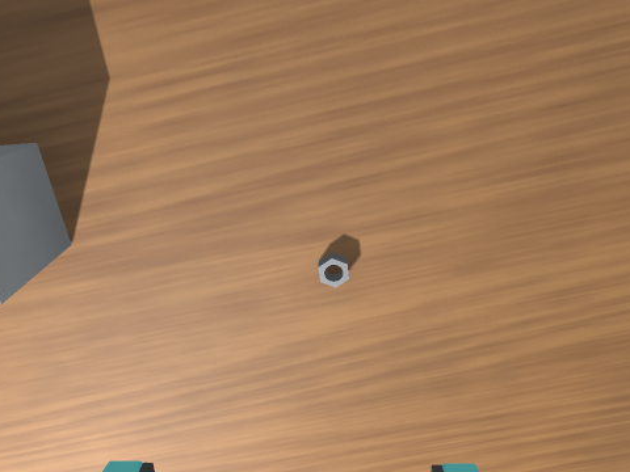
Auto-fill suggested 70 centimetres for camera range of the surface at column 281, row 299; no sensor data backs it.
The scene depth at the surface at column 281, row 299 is 23 centimetres.
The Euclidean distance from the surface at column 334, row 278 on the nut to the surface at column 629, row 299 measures 14 centimetres.
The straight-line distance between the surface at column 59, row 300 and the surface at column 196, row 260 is 7 centimetres.
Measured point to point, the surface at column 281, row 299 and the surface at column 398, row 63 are 12 centimetres apart.
